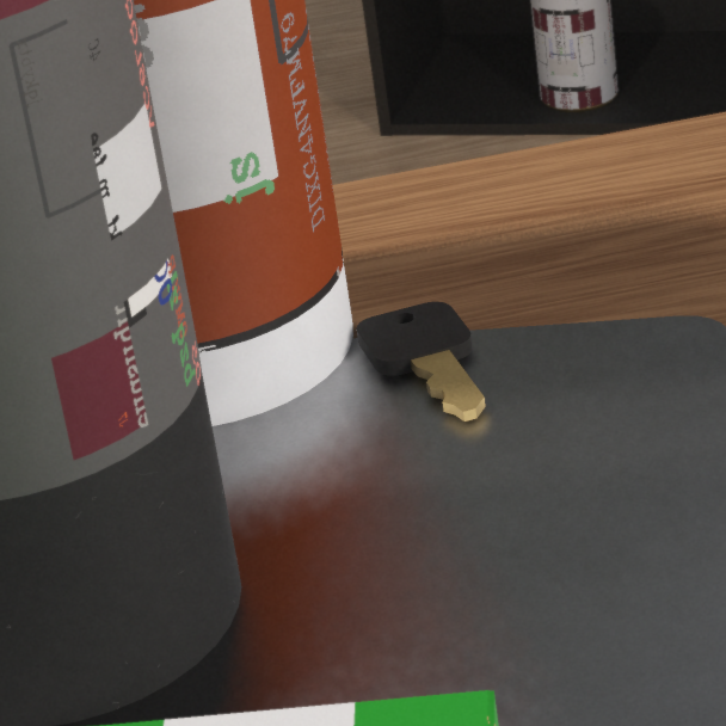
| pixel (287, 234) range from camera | 17 in |
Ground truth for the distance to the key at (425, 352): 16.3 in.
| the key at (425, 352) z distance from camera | 16.3 in |
